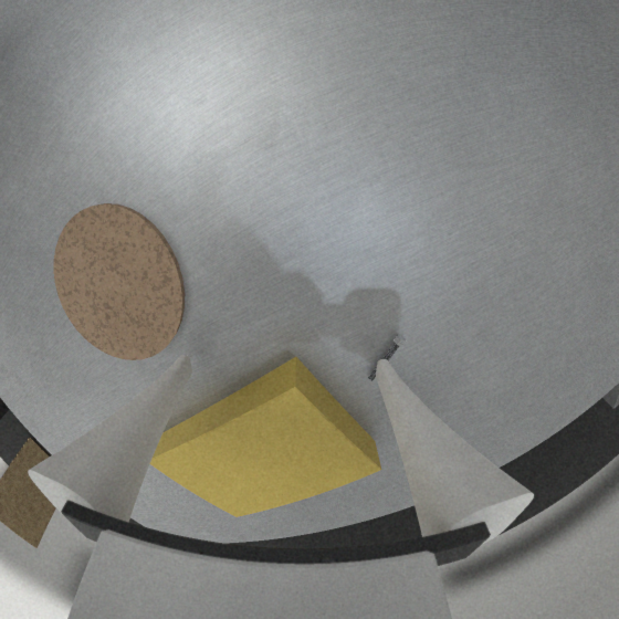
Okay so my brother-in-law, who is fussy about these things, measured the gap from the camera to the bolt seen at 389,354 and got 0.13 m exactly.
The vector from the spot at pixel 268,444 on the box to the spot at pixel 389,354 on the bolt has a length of 0.072 m.
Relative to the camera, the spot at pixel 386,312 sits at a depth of 0.125 m.
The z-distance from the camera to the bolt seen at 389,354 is 0.13 m.
